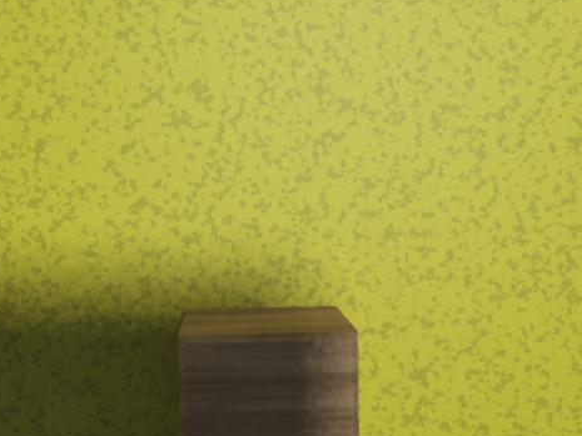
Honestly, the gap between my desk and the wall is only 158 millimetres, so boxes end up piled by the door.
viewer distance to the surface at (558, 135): 110 millimetres
